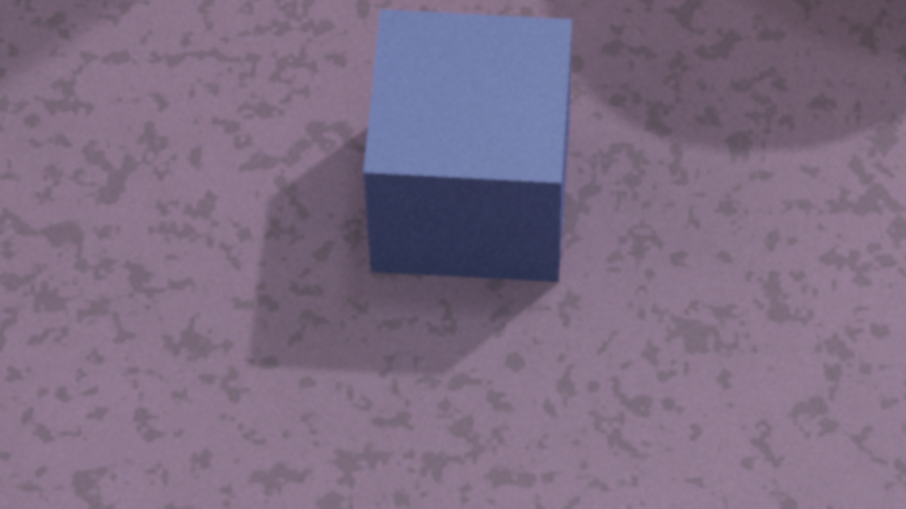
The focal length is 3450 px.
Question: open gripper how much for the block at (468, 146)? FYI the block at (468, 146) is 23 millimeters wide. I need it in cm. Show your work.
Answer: True span: about 2.3 cm (given)
There's nothing to calculate: the width is 2.3 cm.
